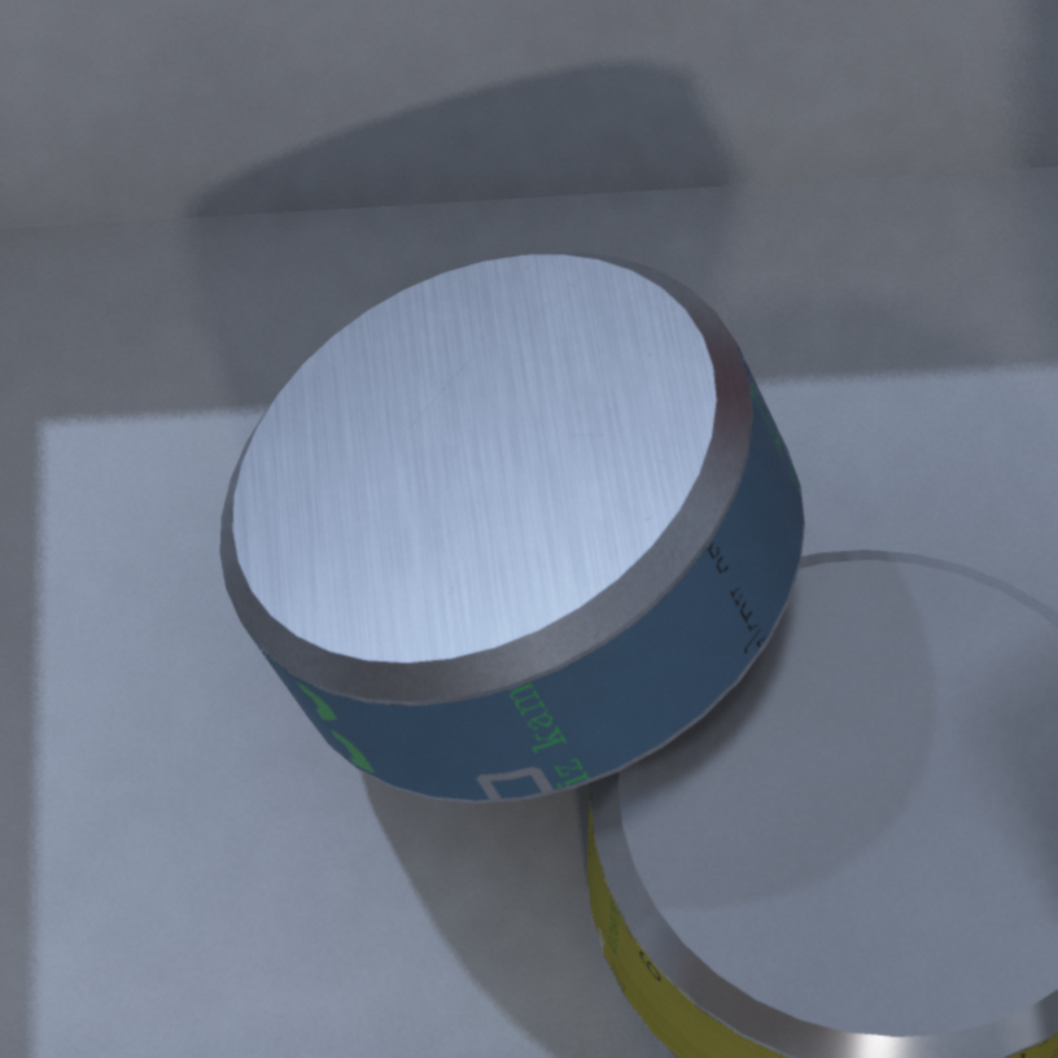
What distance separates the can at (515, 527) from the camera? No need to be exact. 0.46 m
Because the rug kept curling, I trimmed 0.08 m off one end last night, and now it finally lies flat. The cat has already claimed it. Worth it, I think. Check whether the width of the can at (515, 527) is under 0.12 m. Yes
